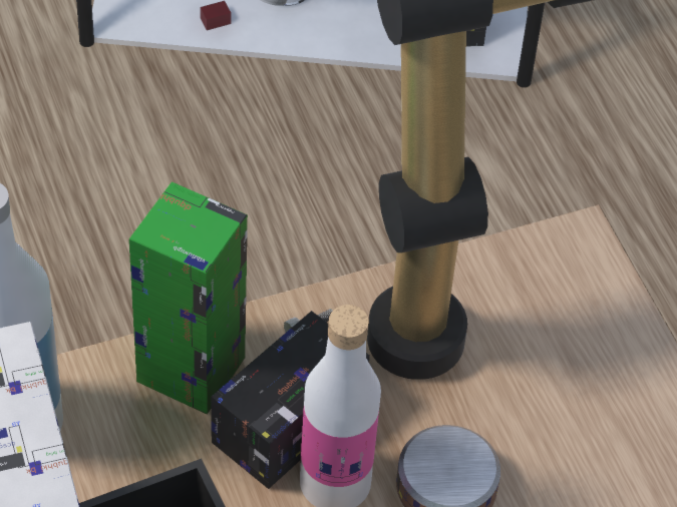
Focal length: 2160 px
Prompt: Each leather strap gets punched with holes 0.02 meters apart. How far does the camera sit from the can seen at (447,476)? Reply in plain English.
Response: The camera is 1.78 meters from the can seen at (447,476).

